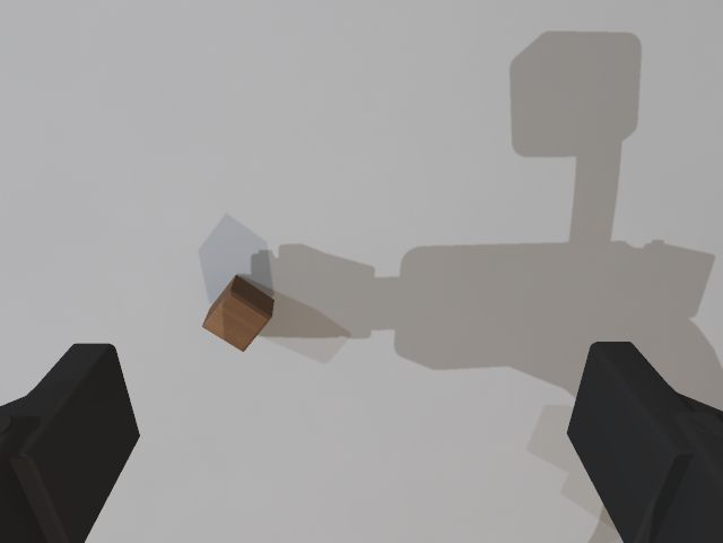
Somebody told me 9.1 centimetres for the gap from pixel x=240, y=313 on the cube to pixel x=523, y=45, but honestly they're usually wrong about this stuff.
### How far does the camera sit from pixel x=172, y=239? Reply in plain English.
The z-distance from the camera to pixel x=172, y=239 is 17.2 centimetres.

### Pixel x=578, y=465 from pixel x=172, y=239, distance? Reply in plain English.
From pixel x=578, y=465 to pixel x=172, y=239 it is 21.3 centimetres.

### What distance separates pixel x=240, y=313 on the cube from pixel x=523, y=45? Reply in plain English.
The distance from pixel x=240, y=313 on the cube to pixel x=523, y=45 is 13.3 centimetres.

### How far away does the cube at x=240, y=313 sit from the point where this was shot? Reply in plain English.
The camera is separated from the cube at x=240, y=313 by 16.6 centimetres.

